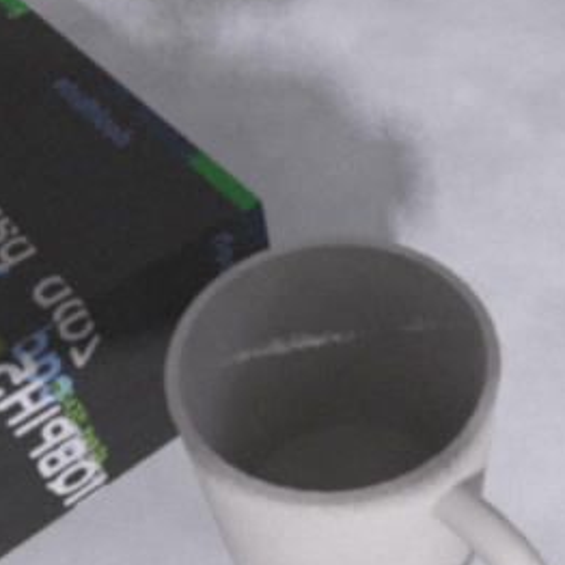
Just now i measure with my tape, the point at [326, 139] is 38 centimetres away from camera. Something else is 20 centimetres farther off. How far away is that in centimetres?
58 centimetres

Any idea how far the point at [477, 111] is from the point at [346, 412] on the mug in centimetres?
18.1 centimetres

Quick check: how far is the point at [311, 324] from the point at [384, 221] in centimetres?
11.9 centimetres

